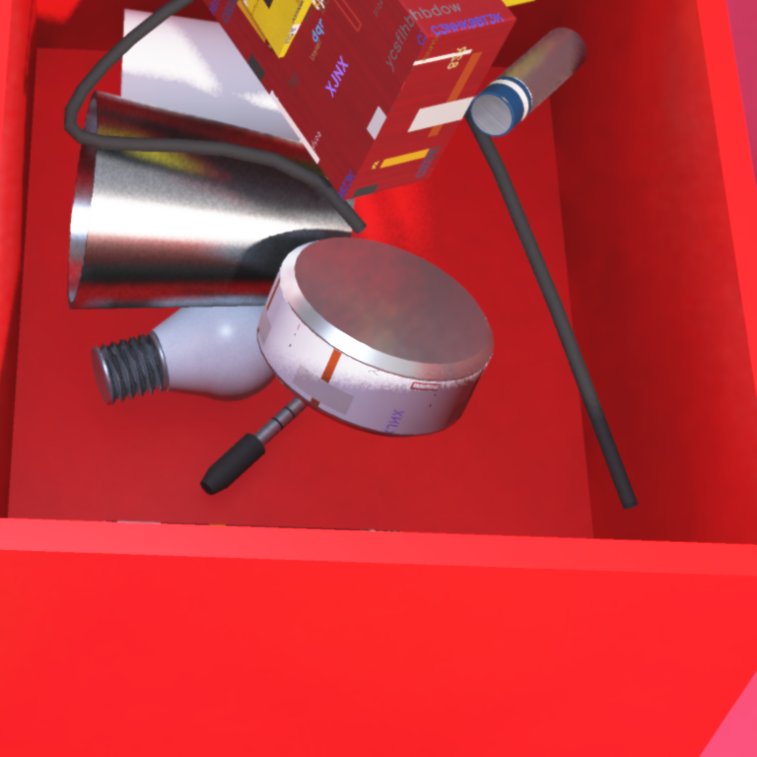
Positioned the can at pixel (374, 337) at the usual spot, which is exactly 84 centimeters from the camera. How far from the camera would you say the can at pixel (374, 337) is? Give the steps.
Depth = 84.0 cm (your figure)
Answer: 84.0 cm
